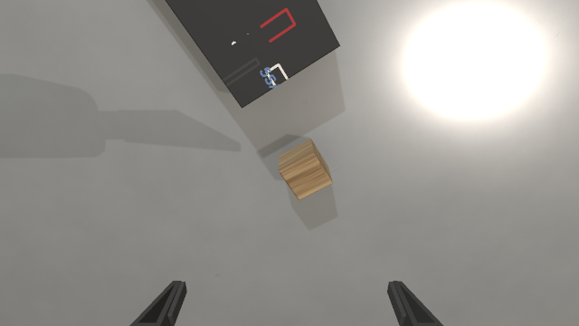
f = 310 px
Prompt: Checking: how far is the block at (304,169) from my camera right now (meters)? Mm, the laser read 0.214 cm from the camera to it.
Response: That 0.214 cm doesn't fit this picture. I'd estimate 0.214 meters.

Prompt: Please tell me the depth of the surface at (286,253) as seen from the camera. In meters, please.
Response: 0.283 meters.

